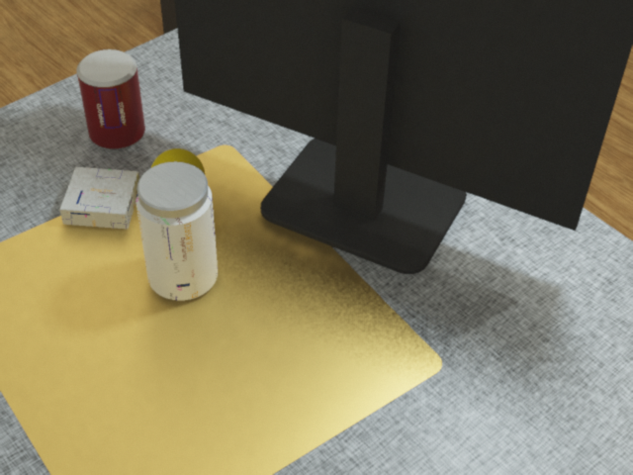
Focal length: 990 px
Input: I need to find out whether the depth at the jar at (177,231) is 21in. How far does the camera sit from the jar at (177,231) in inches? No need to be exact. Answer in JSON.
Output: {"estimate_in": 41}
